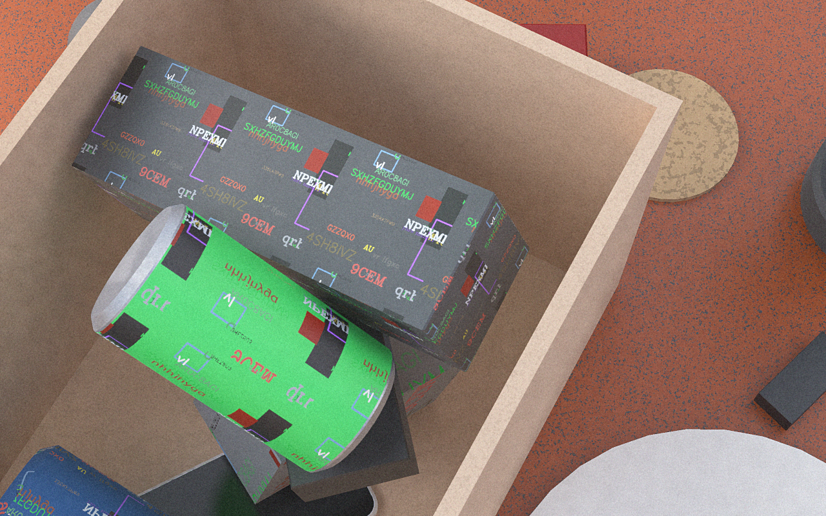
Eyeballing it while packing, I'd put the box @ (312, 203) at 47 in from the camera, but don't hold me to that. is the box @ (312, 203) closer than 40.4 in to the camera yes
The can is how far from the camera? 23.1 in
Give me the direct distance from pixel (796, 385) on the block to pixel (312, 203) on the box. 13 in
